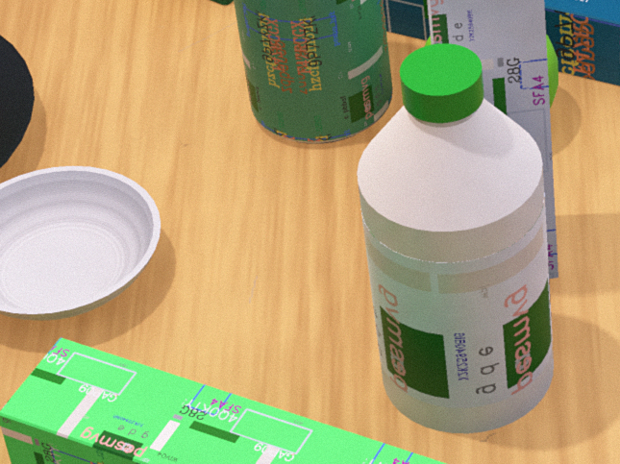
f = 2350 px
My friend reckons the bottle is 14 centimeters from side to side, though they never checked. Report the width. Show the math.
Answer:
Distance from the camera: about 89.1 cm
Opposite edges: (365, 244), (546, 232)
Apparent span = sqrt((546 - 365)^2 + (244 - 232)^2) = 181 px
True span = distance from the camera * apparent span / focal length = 89.1 * 181 / 2350 = 6.9 cm
